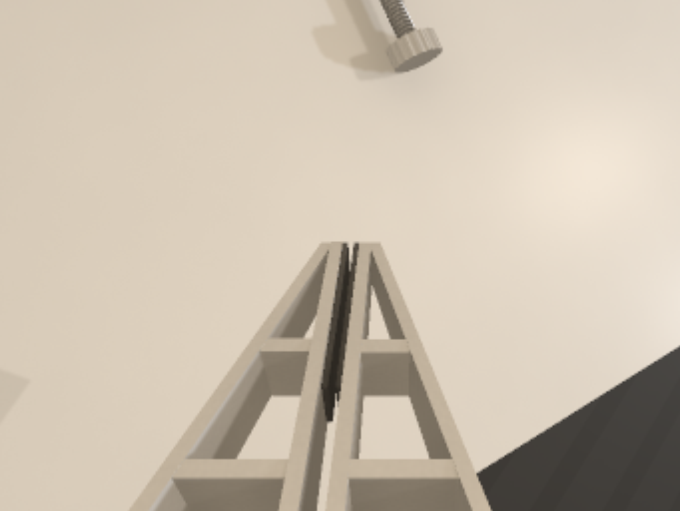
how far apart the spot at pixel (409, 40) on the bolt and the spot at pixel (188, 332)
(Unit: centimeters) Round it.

12

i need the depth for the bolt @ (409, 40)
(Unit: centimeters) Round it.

17

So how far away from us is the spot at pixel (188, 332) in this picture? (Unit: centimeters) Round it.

18

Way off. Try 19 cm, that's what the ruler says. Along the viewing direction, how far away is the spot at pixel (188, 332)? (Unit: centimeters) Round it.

19

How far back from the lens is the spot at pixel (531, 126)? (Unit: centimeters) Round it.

21

